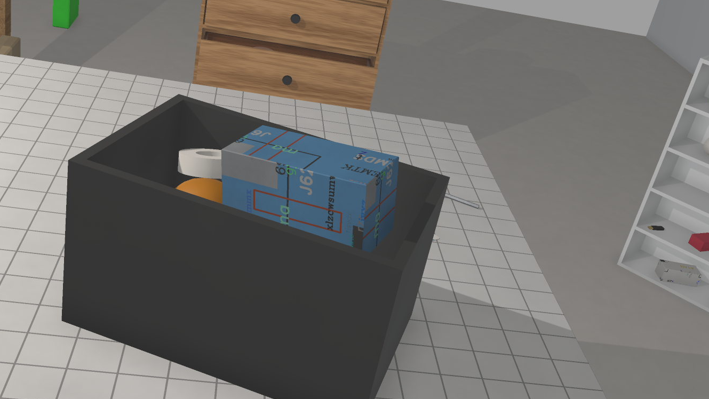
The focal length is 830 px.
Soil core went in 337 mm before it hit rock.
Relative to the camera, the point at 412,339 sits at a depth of 867 mm.
